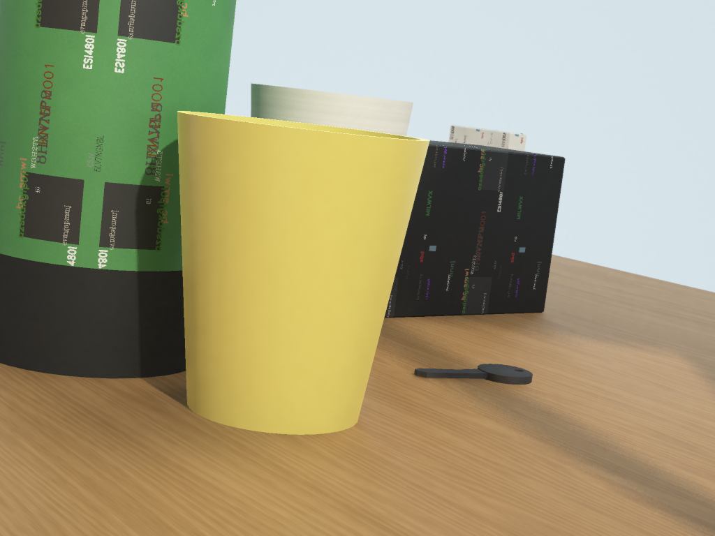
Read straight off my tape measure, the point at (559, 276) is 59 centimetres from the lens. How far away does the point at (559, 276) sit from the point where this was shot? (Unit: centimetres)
59cm.

